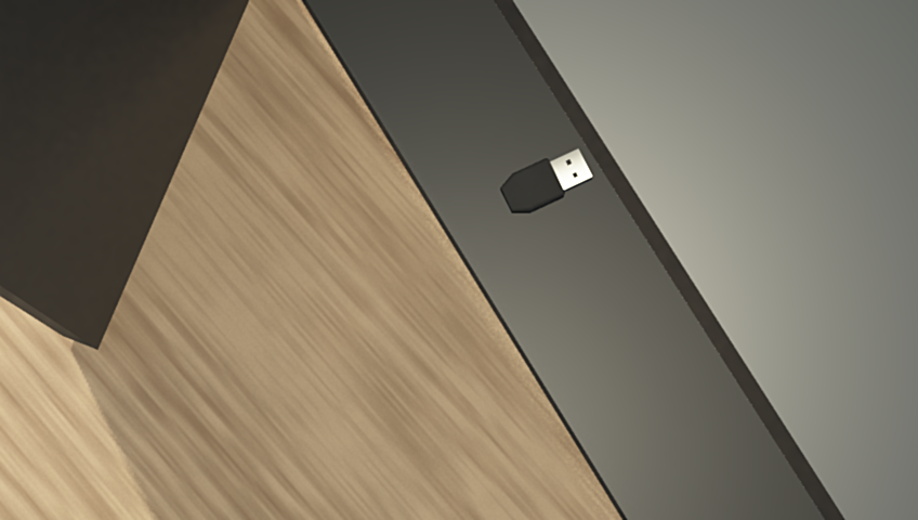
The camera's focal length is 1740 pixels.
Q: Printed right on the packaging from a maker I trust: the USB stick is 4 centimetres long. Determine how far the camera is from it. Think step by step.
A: Actual size = 4.0 cm (as stated)
Endpoints: (506, 200), (585, 163)
Apparent size = sqrt((585 - 506)^2 + (200 - 163)^2) = 87 px
Depth = focal length * actual size / apparent size = 1740 * 4.0 / 87 = 80.0 cm
